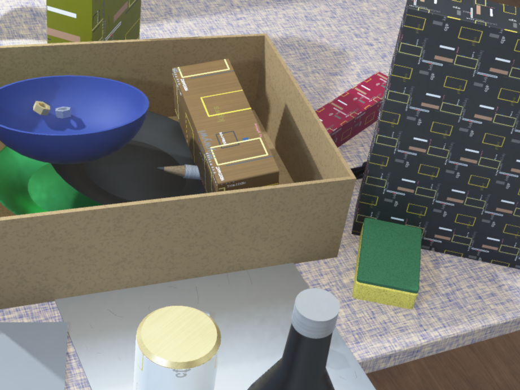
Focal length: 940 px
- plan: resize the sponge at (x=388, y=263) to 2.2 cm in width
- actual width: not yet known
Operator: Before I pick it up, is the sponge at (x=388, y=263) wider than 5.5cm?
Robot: yes
